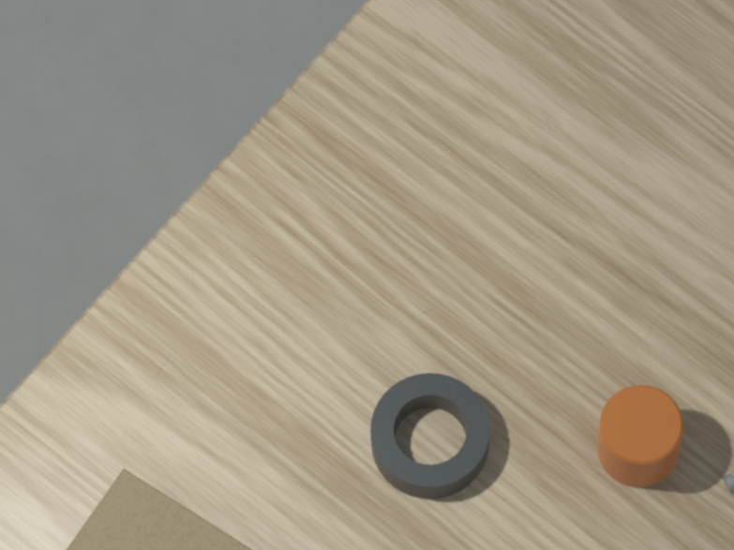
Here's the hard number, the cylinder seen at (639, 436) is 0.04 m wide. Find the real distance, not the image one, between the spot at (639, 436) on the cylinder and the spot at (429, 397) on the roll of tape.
0.11 m
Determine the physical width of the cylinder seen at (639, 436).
0.04 m
